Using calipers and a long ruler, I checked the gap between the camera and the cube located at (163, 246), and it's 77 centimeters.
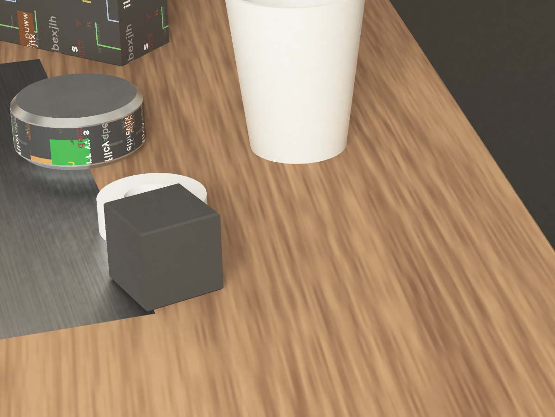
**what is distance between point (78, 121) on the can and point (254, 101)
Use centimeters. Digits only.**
10.5

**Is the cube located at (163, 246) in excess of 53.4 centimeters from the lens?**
Yes

